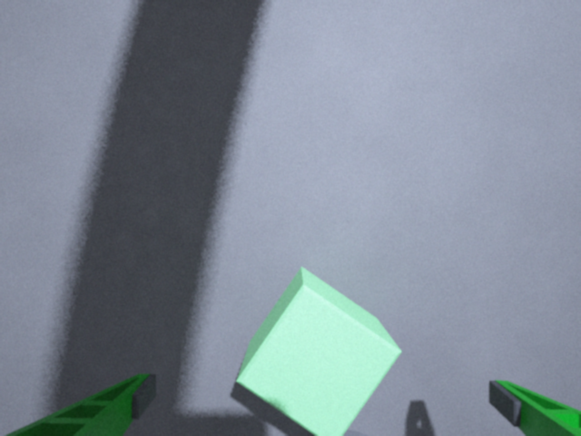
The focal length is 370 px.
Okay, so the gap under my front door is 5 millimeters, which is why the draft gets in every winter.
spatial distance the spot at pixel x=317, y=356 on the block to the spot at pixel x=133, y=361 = 96 millimeters
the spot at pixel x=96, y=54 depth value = 170 millimeters
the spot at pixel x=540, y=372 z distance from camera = 171 millimeters
